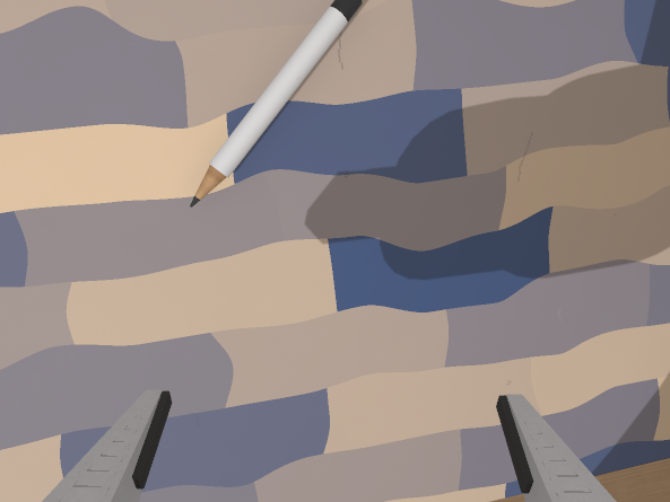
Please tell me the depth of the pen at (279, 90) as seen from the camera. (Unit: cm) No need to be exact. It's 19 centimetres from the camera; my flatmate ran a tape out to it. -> 19 centimetres.
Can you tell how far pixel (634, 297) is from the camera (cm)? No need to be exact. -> 24 centimetres.
